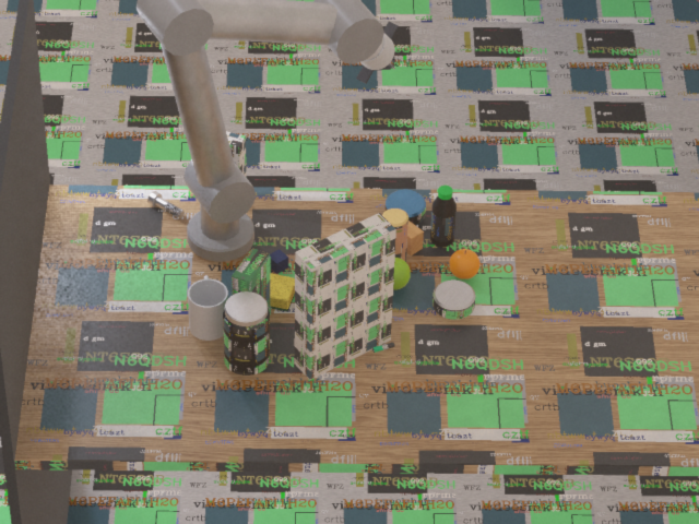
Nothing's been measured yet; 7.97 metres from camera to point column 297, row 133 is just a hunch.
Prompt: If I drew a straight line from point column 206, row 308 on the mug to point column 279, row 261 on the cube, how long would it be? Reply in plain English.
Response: Somewhere around 0.25 metres.

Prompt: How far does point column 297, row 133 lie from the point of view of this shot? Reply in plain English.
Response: Roughly 6.36 metres from the viewpoint.

